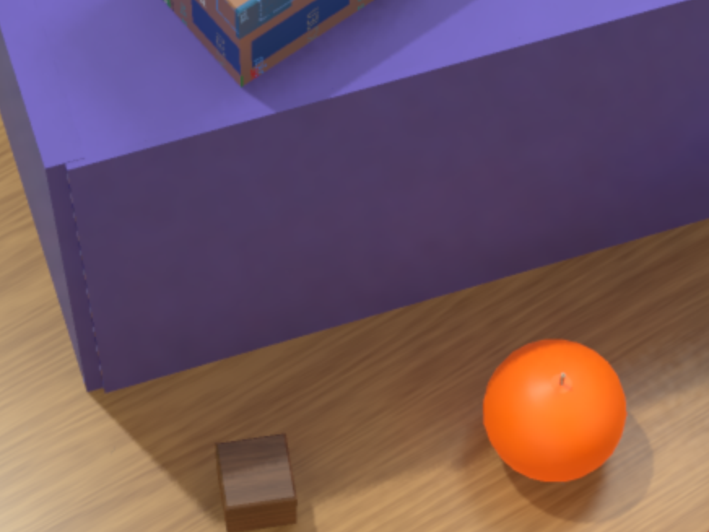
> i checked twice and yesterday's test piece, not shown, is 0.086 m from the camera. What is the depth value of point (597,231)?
1.275 m
